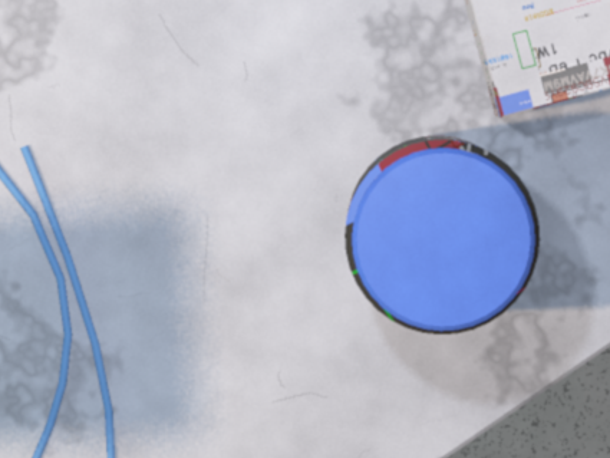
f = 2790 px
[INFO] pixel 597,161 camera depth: 1327 mm
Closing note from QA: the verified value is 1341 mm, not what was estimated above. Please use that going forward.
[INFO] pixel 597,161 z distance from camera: 1341 mm
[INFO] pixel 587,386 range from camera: 2270 mm
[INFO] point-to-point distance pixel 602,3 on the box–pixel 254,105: 181 mm
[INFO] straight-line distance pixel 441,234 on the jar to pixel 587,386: 1083 mm
